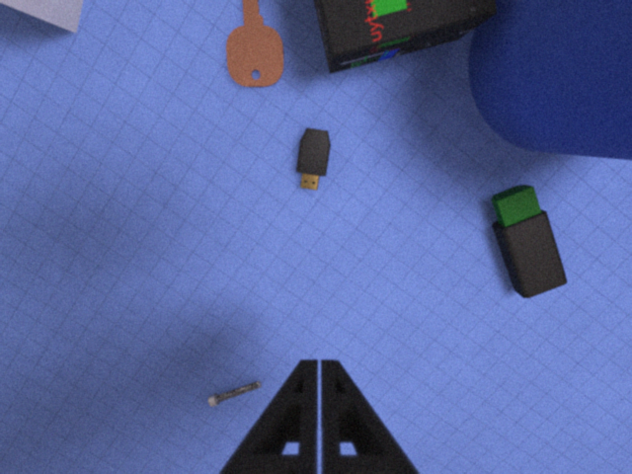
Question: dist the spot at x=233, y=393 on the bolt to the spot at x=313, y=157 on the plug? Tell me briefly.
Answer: ~13.1 centimeters

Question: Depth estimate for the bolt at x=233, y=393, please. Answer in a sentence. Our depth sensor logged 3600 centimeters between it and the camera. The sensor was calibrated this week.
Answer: I think there's been a mix-up: it looks like 21 centimeters, not 3600 centimeters.

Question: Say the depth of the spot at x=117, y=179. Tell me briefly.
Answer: 18.7 centimeters.

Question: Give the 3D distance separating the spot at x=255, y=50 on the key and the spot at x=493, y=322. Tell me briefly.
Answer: Approximately 17.3 centimeters.

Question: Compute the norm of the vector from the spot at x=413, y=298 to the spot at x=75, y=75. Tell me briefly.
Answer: I'd say 18.8 centimeters.

